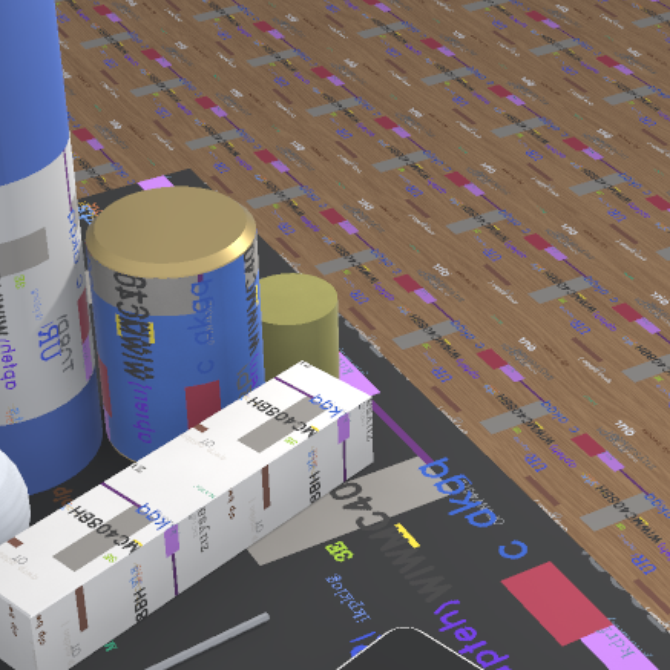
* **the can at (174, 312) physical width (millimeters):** 72
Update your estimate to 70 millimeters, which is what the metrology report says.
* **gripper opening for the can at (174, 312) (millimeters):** 70
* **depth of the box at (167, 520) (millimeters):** 750
